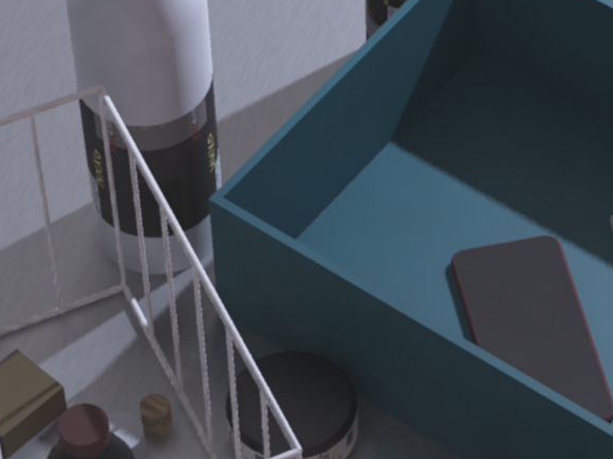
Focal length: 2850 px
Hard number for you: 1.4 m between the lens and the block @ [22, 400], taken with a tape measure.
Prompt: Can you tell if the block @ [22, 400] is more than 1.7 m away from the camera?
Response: no

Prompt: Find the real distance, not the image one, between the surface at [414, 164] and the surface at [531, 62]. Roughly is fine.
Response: about 0.1 m

